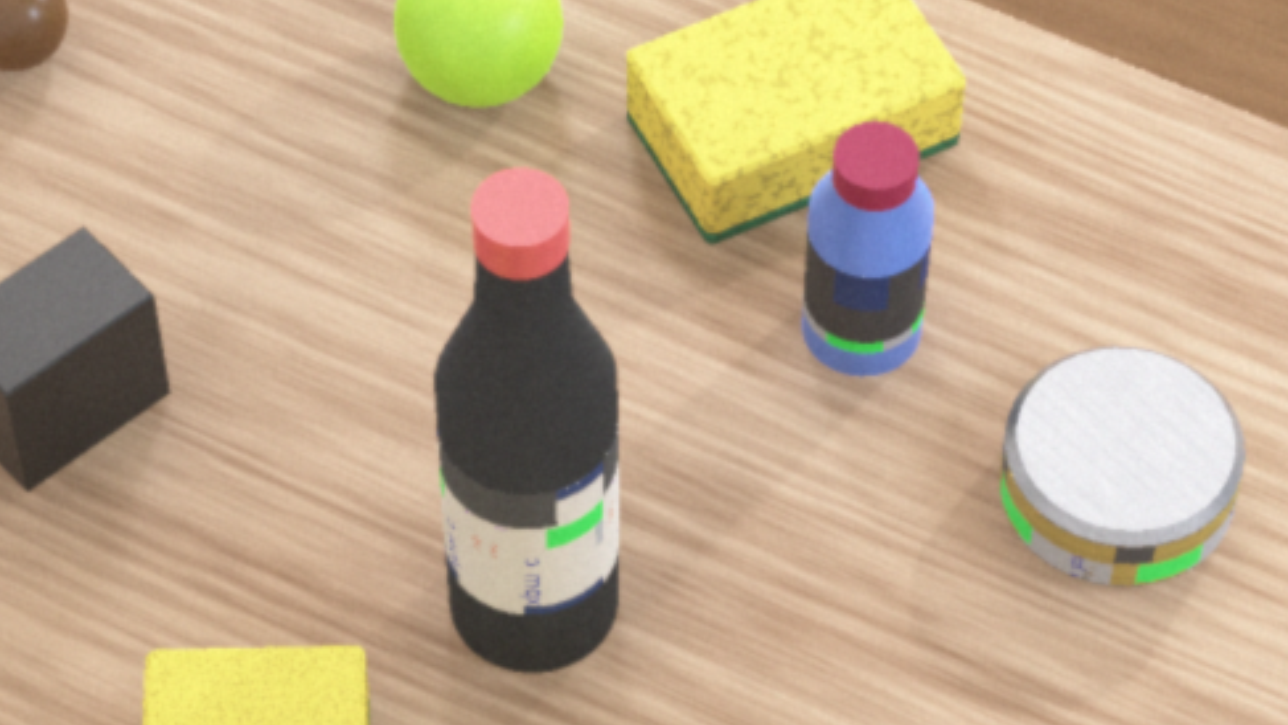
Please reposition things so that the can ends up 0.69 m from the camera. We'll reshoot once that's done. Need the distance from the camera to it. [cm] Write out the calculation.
Real span ≈ 8.3 cm
Edges: (1002, 442), (1236, 489)
Span in pixels = √((1236 − 1002)² + (489 − 442)²) = 239 px
Focal length ≈ 4060 px
Depth = focal length × real span ÷ span in pixels = 4060 × 8.3 ÷ 239 = 141.0 cm
